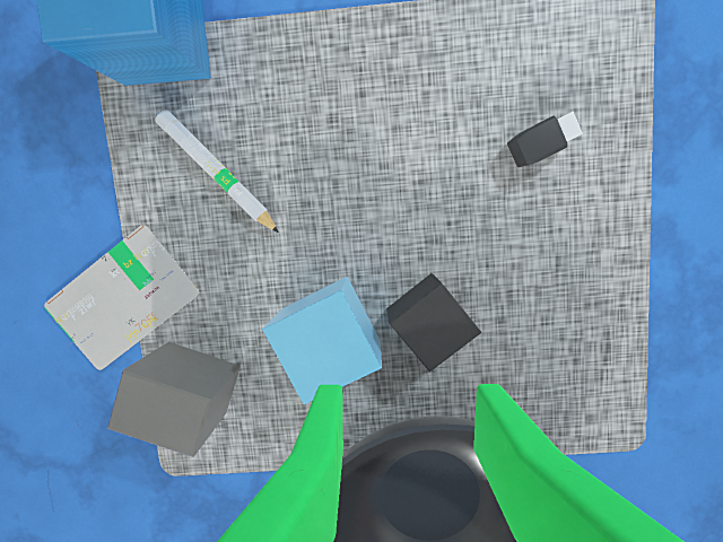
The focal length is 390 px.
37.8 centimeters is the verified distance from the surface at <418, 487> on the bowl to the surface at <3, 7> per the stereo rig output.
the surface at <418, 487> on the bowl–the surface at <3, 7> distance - 37.8 centimeters
